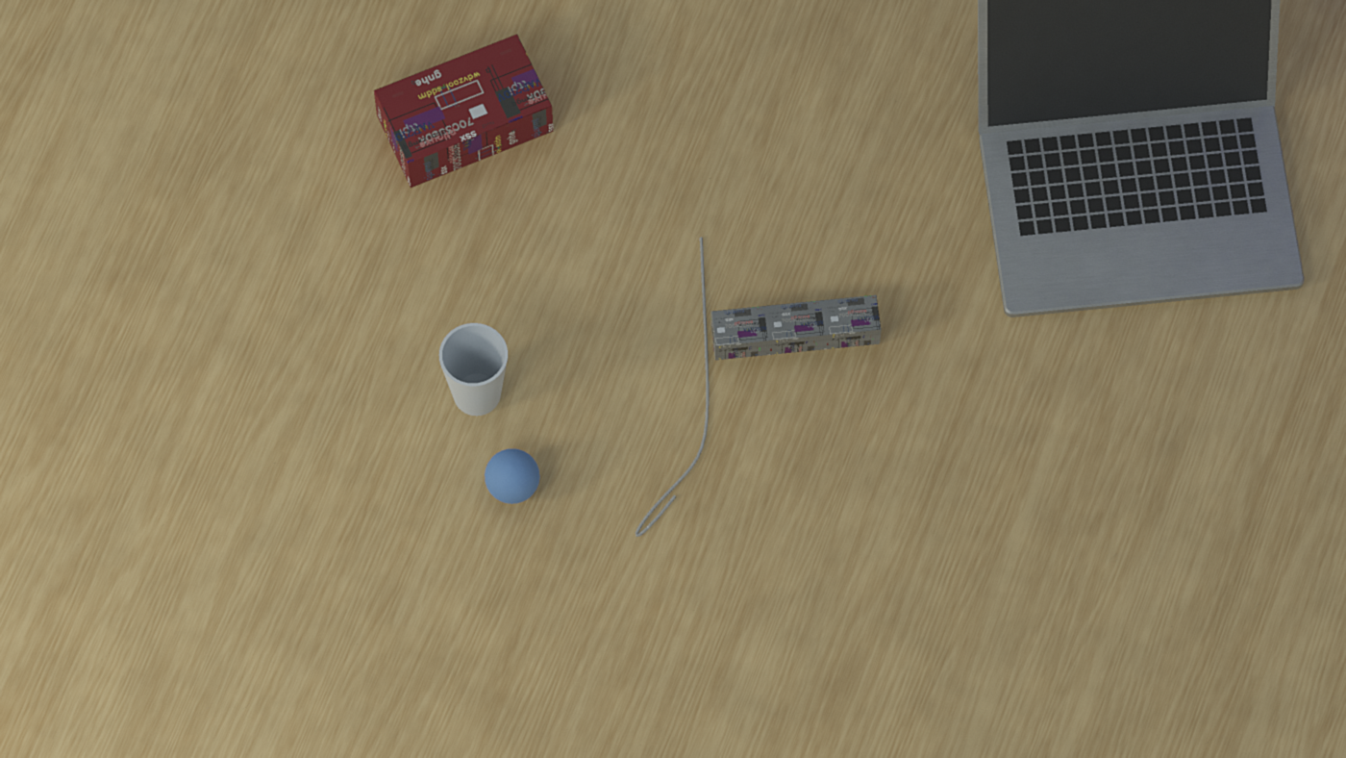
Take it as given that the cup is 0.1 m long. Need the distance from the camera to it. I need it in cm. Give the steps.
True size = 10.0 cm, as given
Opposite edges: (473, 323), (473, 415)
Apparent size = 415 − 323 = 92 px
Focal length ≈ 4960 px
Distance = focal length × true size / apparent size = 4960 × 10.0 / 92 = 539.1 cm
